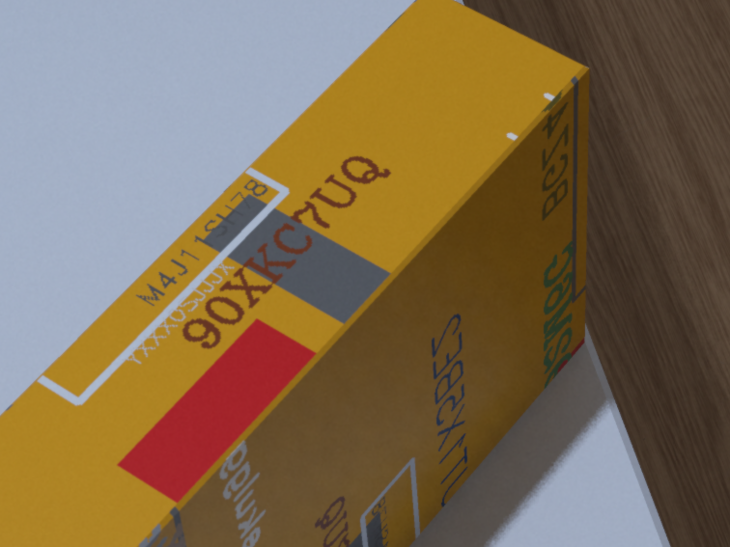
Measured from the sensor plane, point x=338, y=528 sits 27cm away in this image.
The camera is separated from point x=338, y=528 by 27cm.
